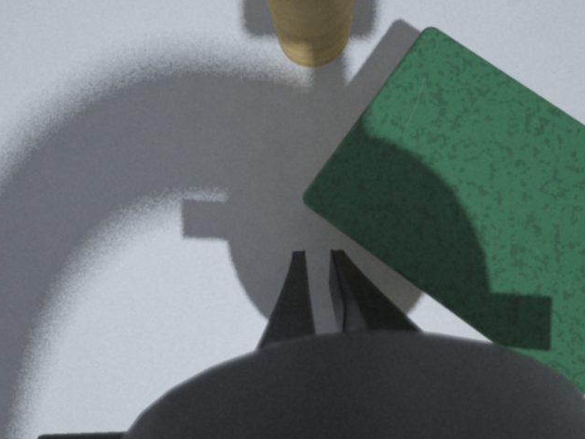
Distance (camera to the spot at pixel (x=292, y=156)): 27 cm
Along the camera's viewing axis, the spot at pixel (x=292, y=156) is 27 cm out.
